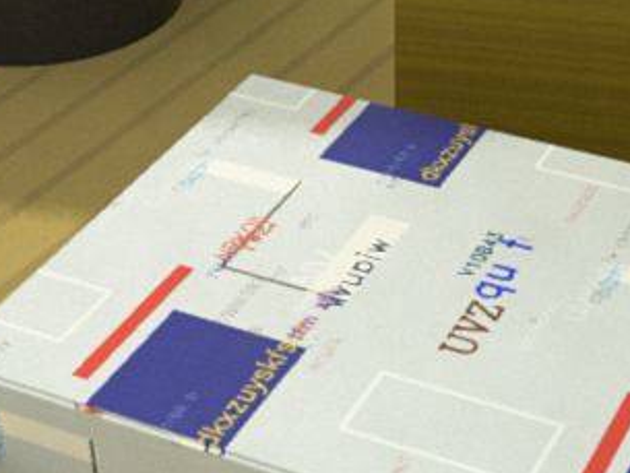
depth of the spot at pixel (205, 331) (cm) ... 35
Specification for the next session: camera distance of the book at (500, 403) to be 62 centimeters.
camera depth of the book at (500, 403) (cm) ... 33
